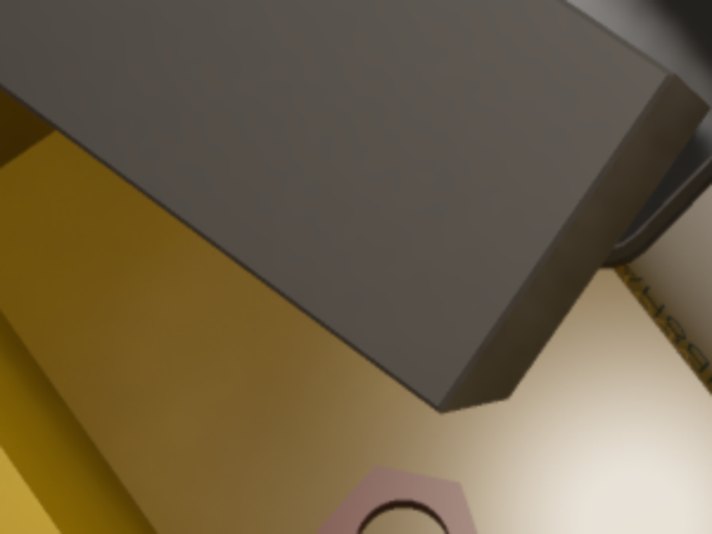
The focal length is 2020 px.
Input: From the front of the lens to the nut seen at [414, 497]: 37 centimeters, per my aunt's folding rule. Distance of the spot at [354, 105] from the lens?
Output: That's 24 centimeters.
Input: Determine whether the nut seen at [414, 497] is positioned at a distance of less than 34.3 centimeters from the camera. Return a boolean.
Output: false
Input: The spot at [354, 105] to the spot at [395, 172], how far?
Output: It comes to 0.9 centimeters.
